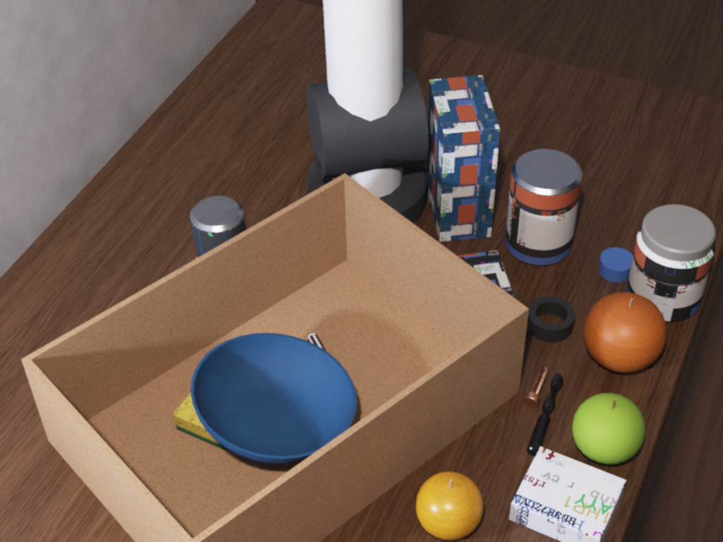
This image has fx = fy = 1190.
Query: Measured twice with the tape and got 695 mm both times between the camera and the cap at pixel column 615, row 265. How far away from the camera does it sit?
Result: 695 mm
